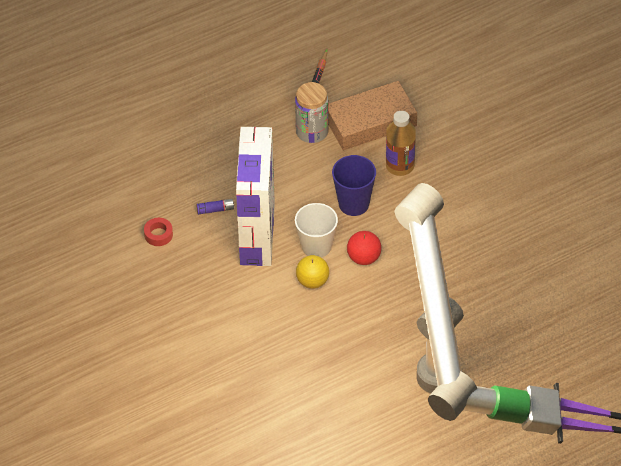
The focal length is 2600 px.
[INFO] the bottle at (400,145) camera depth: 498 centimetres
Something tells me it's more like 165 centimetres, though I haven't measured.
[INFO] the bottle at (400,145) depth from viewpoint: 498 centimetres
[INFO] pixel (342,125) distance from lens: 507 centimetres
